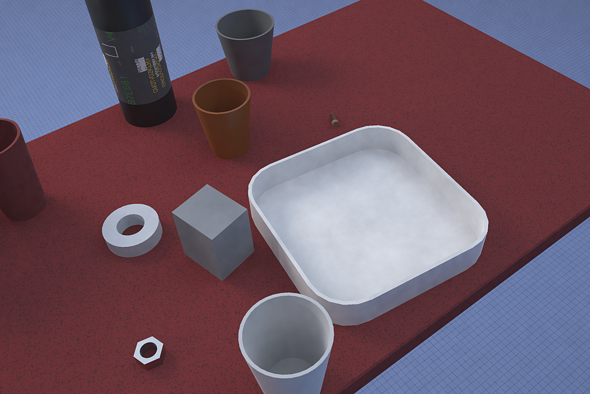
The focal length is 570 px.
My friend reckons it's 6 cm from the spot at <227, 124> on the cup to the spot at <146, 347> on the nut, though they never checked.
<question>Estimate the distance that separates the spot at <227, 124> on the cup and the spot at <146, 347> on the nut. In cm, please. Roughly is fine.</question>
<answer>28</answer>
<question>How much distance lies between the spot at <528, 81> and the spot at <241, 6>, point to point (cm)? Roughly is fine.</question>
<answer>228</answer>
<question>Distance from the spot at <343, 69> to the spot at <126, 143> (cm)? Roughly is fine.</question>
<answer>34</answer>
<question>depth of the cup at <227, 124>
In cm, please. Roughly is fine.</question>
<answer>70</answer>
